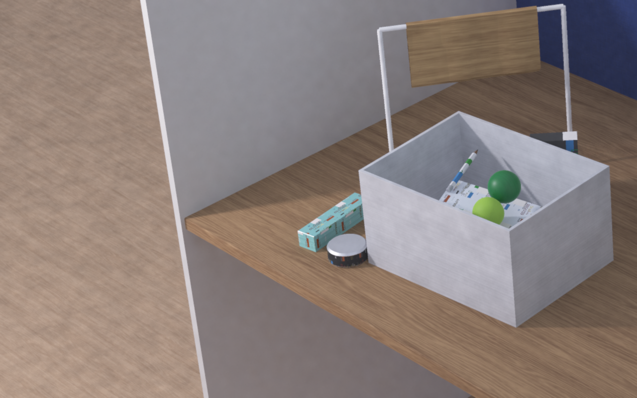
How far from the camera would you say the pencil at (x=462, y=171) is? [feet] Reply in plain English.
It's about 14.9 feet away.

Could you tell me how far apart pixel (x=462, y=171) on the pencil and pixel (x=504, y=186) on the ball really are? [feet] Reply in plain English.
It comes to 0.5 feet.

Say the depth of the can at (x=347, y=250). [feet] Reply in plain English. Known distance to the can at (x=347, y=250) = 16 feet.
16 feet from the camera.

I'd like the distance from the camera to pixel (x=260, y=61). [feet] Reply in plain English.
16.8 feet.

